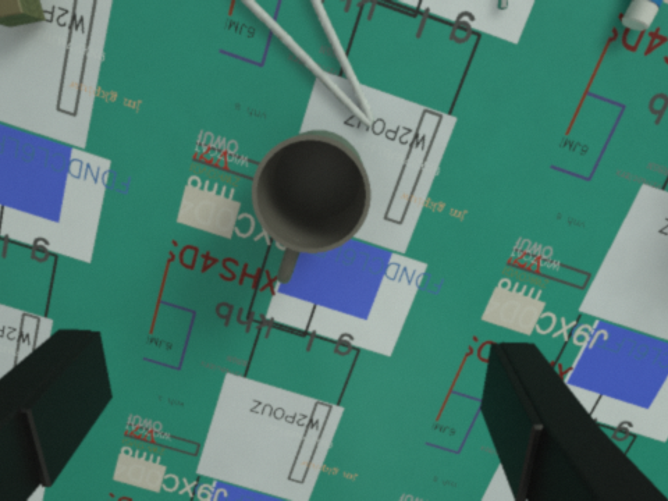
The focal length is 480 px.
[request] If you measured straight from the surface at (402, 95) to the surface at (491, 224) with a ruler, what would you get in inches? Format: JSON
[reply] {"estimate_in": 4.9}
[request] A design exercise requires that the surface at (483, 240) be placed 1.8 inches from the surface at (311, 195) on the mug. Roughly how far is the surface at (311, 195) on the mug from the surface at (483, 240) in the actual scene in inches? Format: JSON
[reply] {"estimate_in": 5.7}
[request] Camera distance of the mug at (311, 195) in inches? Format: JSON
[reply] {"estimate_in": 14.9}
